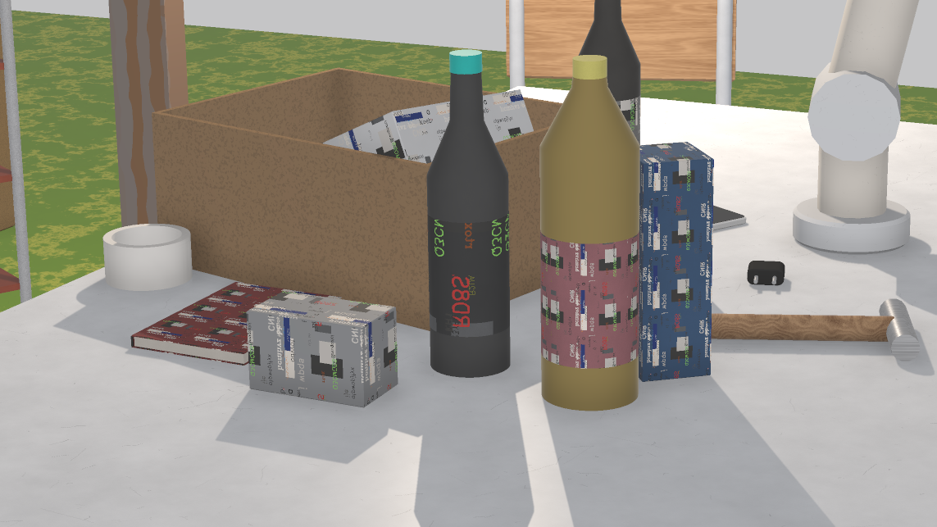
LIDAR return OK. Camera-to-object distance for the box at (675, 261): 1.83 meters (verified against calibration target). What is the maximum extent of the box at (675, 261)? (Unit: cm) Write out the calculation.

Distance = 183.0 cm (from the question)
Endpoints: (675, 378), (676, 143)
Apparent size = sqrt((676 - 675)**2 + (378 - 143)**2) = 235 px
Focal length ~ 2090 px
True size = distance * apparent size / focal length = 183.0 * 235 / 2090 = 20.6 cm
